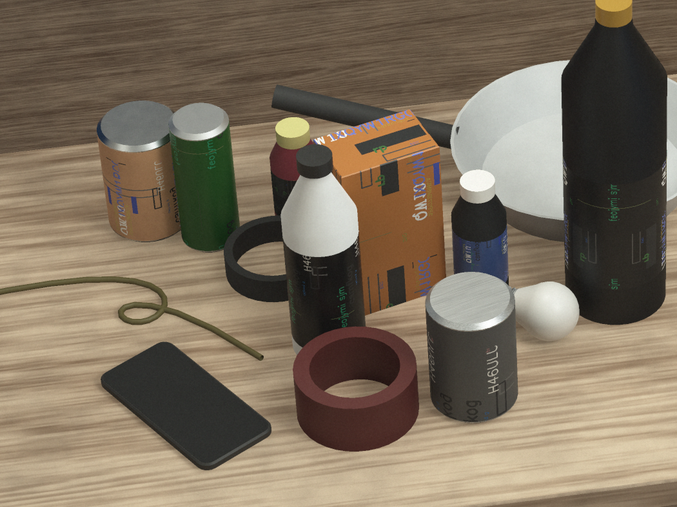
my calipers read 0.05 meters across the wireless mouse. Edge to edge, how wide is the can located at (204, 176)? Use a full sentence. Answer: The physical width of the can located at (204, 176) comes out to 0.05 meters.
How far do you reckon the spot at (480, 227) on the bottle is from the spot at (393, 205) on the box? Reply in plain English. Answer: Straight-line distance, the spot at (480, 227) on the bottle to the spot at (393, 205) on the box: 0.08 meters.
